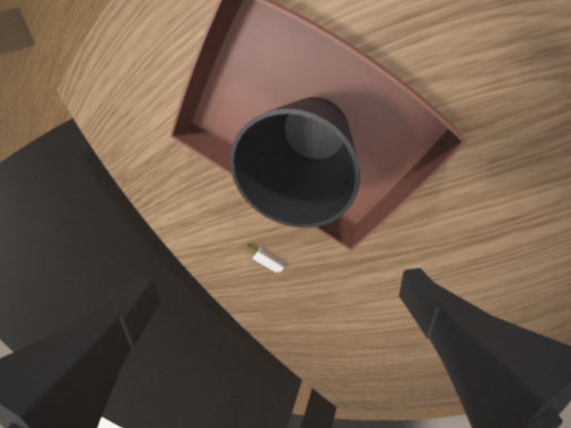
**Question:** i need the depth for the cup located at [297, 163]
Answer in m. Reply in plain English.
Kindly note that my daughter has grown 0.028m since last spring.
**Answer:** The cup located at [297, 163] is at a depth of 0.244m.

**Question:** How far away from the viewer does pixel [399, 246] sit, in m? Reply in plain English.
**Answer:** Seen from the camera, pixel [399, 246] lies at a depth of 0.294m.

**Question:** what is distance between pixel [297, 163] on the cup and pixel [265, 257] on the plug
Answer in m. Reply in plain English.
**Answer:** Measured in 3D, the distance from pixel [297, 163] on the cup to pixel [265, 257] on the plug is 0.15m.

